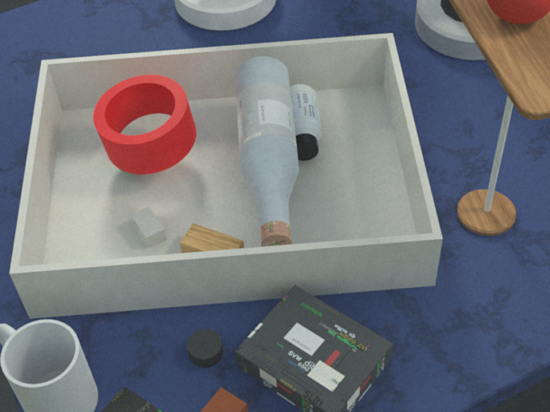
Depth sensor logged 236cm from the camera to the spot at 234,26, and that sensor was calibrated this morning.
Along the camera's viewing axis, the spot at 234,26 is 236cm out.
